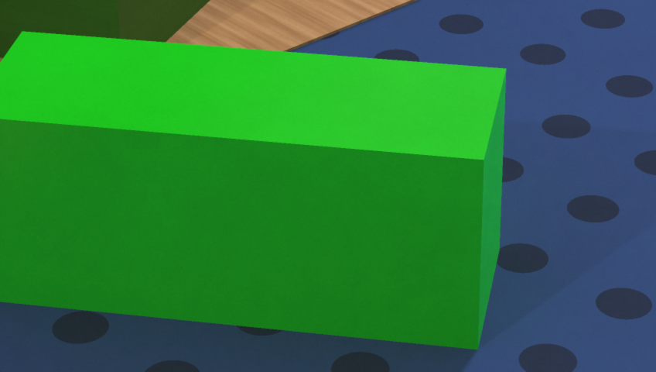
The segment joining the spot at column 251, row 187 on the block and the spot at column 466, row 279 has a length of 6.1 centimetres.
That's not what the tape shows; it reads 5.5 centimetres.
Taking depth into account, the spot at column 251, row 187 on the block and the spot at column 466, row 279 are 5.5 centimetres apart.
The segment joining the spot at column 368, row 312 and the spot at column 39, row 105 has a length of 9.3 centimetres.
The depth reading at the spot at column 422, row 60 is 61.7 centimetres.
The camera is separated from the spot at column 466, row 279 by 47.9 centimetres.
